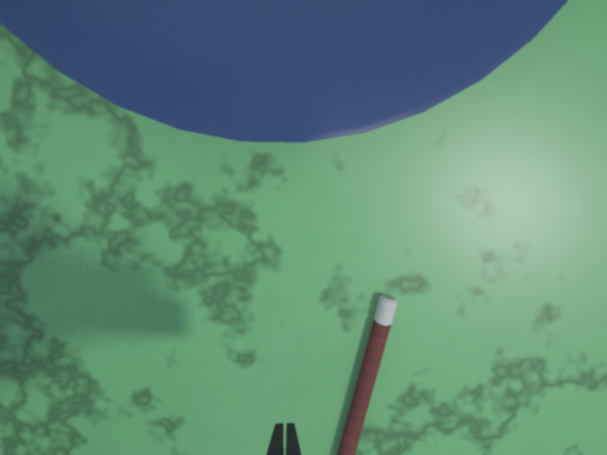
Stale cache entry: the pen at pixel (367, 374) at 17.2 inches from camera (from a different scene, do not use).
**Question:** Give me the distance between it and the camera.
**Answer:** 8.6 inches

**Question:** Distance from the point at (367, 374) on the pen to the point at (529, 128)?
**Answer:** 4.7 inches

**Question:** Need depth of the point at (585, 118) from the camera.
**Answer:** 8 inches

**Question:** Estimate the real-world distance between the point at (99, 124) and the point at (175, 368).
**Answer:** 4.2 inches

